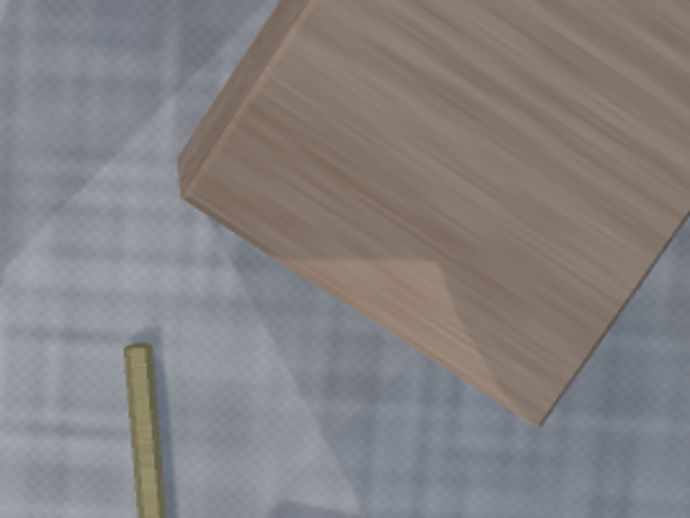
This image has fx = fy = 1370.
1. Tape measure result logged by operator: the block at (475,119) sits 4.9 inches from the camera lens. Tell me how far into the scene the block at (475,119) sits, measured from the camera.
4.9 inches
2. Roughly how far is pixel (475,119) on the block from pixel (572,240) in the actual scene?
Approximately 0.6 inches
